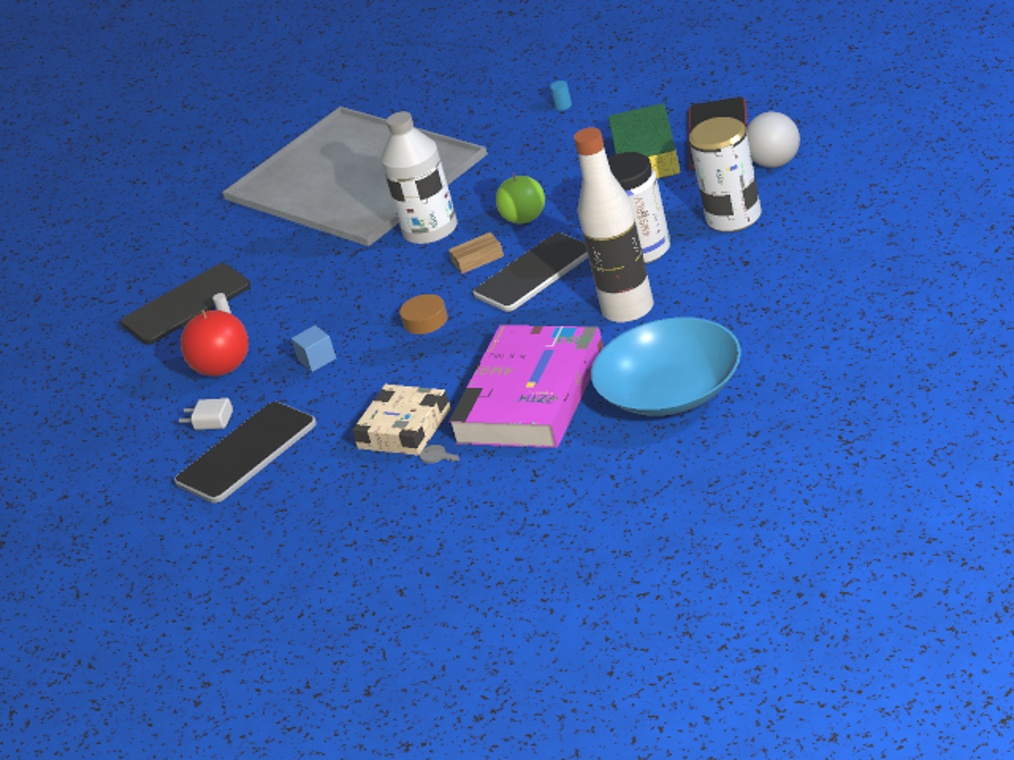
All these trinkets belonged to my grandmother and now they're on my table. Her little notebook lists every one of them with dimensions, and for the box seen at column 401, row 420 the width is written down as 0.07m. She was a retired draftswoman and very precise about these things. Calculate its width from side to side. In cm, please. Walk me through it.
True size ≈ 7.0 cm (given)
Answer: 7.0 cm
